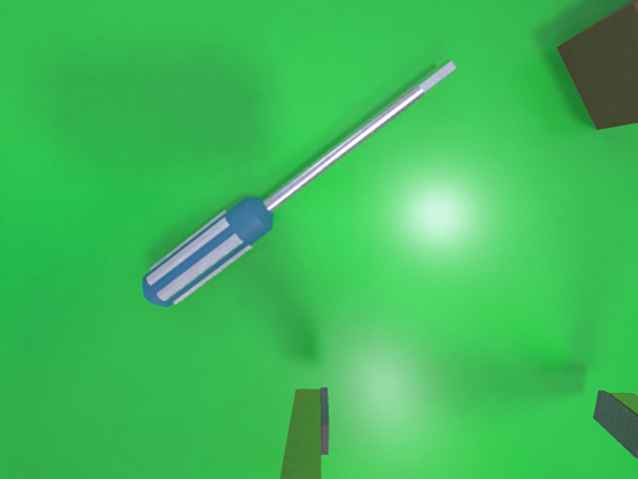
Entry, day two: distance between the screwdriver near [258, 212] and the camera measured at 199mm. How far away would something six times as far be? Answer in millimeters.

1194mm

